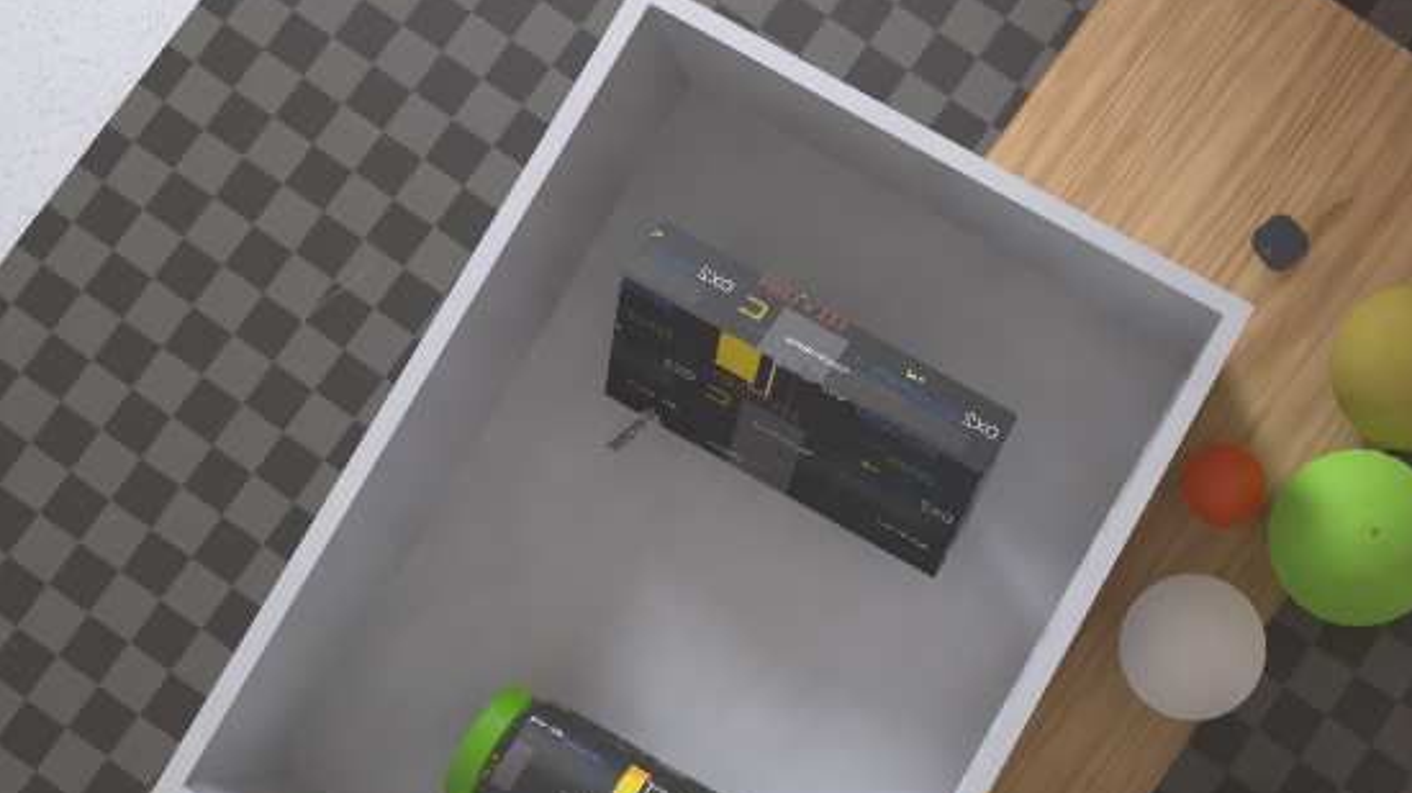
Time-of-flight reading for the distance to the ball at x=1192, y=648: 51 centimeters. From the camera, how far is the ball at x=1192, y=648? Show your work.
Distance ≈ 51.0 cm, as given
No estimate is needed, so the answer is 51.0 cm.
